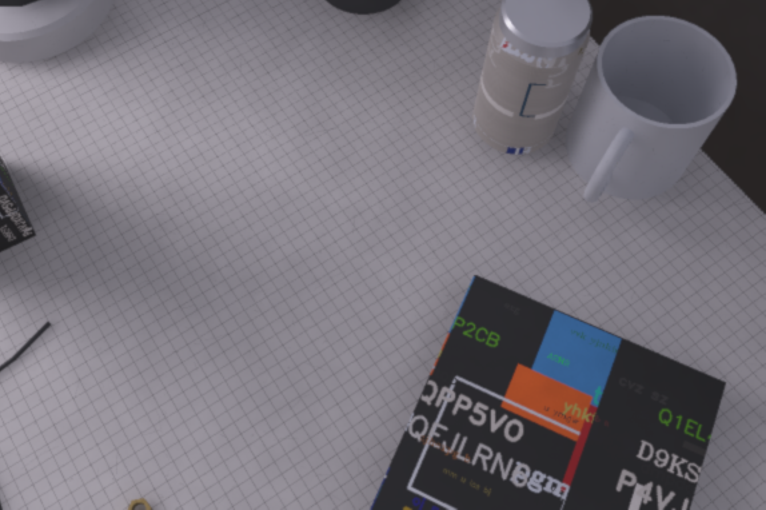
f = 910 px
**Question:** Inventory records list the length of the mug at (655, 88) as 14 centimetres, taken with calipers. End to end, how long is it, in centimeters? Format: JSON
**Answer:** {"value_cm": 14}

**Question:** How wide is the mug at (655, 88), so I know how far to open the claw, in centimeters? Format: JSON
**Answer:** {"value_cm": 9}

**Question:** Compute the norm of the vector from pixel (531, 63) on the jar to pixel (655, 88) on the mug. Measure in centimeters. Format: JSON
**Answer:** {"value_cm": 15.5}

